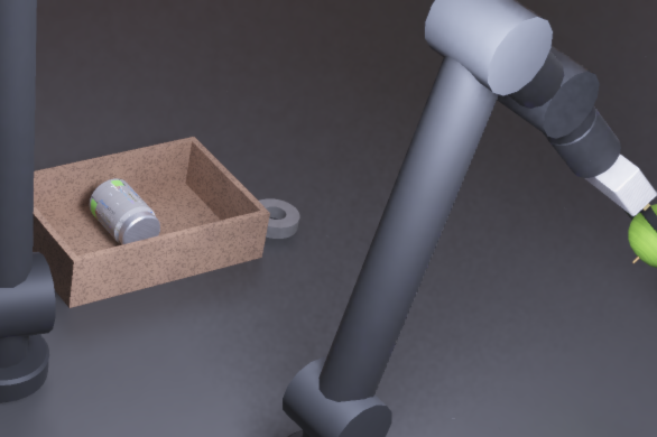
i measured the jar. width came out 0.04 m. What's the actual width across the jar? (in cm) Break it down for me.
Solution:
Real size ≈ 4.0 cm (from the question)
No estimate is needed, so the answer is 4.0 cm.
